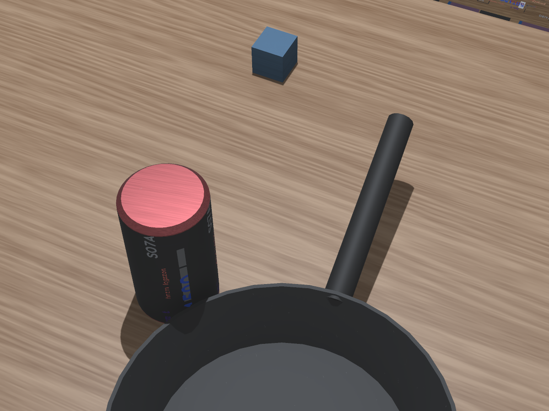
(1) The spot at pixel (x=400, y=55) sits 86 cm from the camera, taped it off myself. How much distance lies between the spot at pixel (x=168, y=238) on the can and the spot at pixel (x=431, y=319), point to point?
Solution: 20.8 cm.
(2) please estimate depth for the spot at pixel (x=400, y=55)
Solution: 86 cm.
